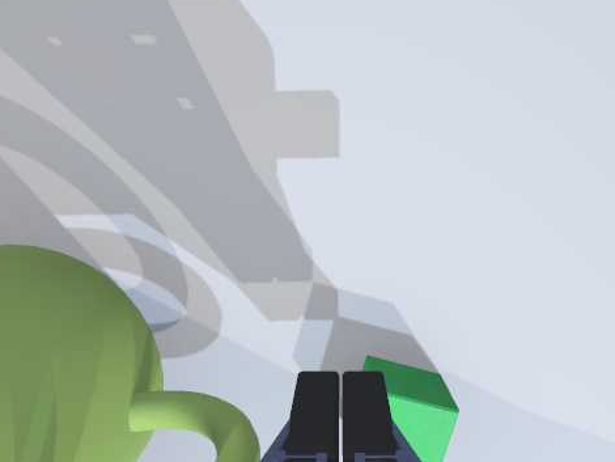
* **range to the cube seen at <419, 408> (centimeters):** 13.2
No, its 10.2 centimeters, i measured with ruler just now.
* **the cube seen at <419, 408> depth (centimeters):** 10.2
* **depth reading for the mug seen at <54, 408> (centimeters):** 8.1
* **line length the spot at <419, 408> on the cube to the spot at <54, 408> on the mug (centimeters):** 6.7
